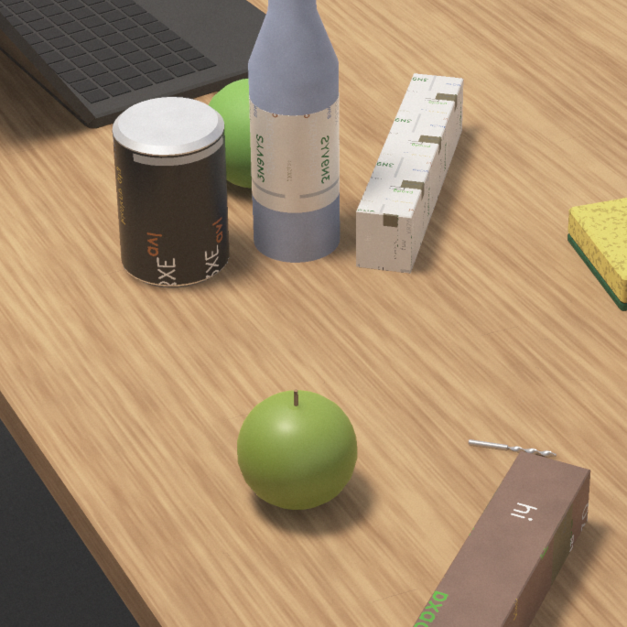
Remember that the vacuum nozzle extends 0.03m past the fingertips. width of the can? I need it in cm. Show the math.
Distance ≈ 141.8 cm
Edge pixels: (116, 194), (226, 190)
Size in pixels = √((226 − 116)² + (194 − 190)²) = 110 px
Focal length ≈ 2140 px
True size = distance × size in pixels ÷ focal length = 141.8 × 110 ÷ 2140 = 7.3 cm
